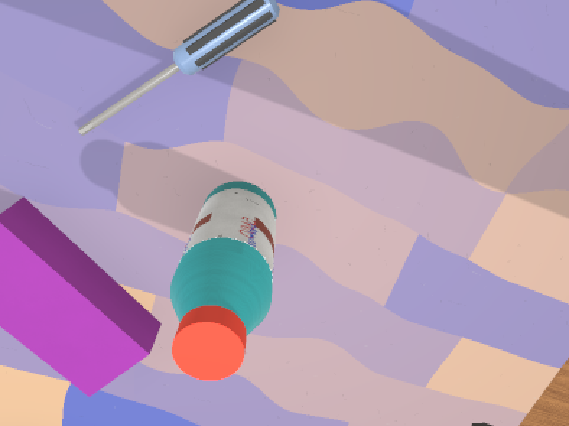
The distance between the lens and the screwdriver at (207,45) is 297 mm.
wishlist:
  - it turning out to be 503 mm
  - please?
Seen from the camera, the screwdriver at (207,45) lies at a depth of 297 mm.
